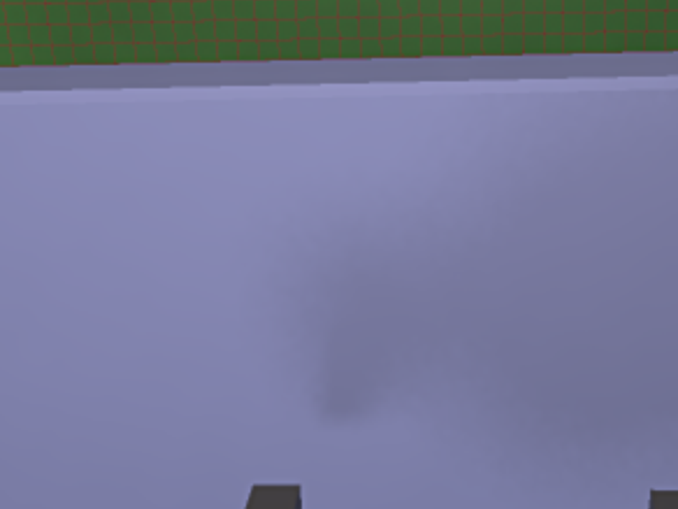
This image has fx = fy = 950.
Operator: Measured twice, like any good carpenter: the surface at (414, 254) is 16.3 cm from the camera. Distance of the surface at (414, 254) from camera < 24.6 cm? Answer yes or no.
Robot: Yes
